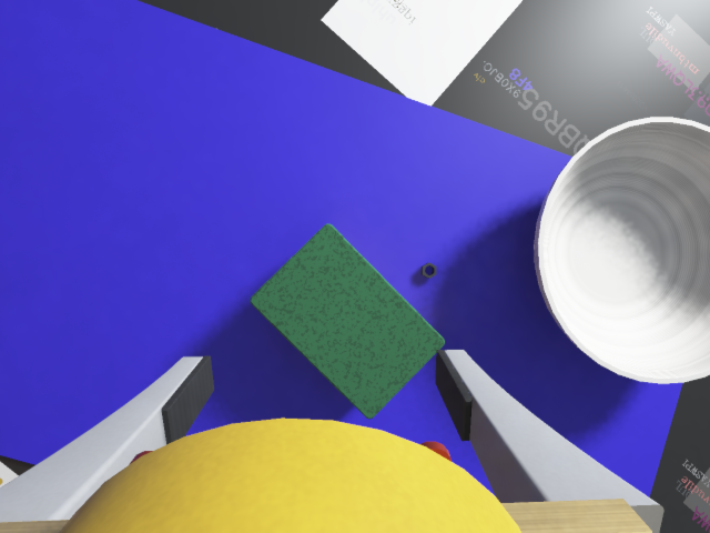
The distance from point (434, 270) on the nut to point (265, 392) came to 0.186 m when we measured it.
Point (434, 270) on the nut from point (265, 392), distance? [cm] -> Using the given value, 18.6 centimeters.
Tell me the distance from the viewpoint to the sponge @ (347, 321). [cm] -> 27.4 centimeters.
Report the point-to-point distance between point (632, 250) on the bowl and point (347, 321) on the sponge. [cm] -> It comes to 28 centimeters.
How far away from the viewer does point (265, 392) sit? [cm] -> The camera is 31.8 centimeters from point (265, 392).
